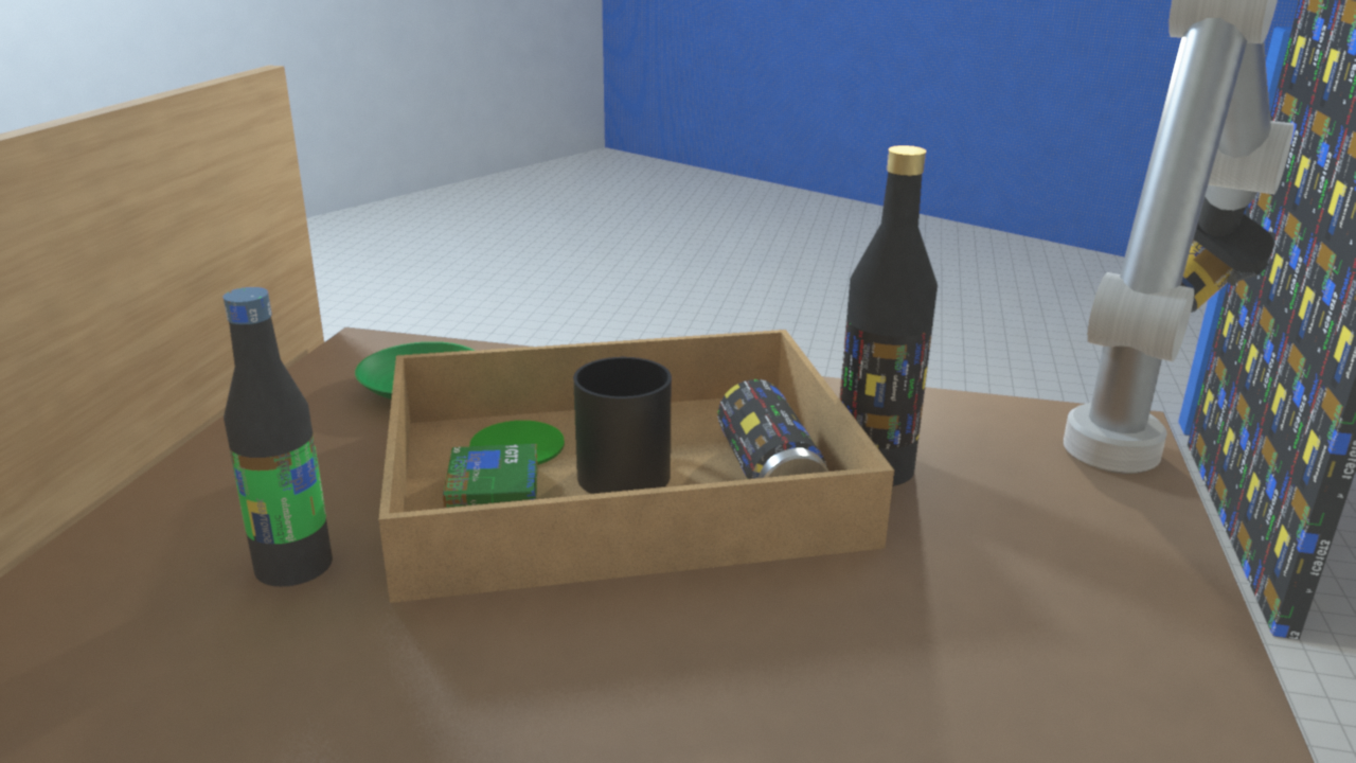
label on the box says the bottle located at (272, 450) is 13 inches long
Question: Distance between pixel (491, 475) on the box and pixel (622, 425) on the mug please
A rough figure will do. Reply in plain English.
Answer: The Euclidean distance from pixel (491, 475) on the box to pixel (622, 425) on the mug measures 7 inches.

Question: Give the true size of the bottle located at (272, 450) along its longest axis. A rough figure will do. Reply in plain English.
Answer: The span of the bottle located at (272, 450) along its longest direction is 13 inches.

